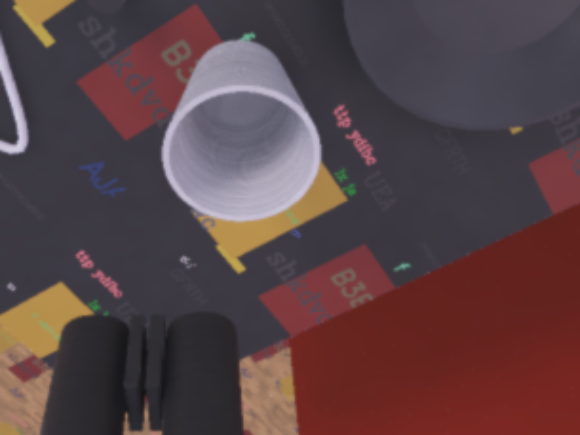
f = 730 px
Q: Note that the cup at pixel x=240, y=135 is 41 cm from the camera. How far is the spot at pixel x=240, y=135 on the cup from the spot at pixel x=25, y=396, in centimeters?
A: approx. 158.3 centimetres
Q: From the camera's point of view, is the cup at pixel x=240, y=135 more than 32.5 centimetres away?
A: yep
